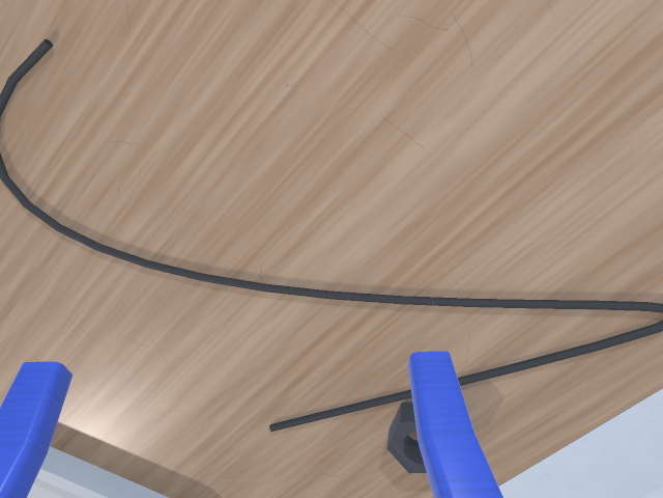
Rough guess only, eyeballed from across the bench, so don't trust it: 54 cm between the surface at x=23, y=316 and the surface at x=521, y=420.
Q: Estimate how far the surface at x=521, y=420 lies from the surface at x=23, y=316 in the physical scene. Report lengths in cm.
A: 23.4 cm
